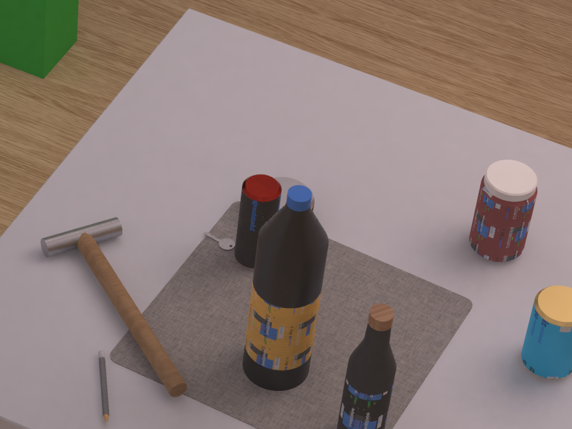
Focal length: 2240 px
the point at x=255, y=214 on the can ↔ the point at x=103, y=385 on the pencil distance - 0.31 m
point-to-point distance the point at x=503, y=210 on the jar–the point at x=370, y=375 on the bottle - 0.41 m
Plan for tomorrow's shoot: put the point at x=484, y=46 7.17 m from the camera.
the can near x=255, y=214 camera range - 2.98 m
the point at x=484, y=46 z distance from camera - 4.53 m
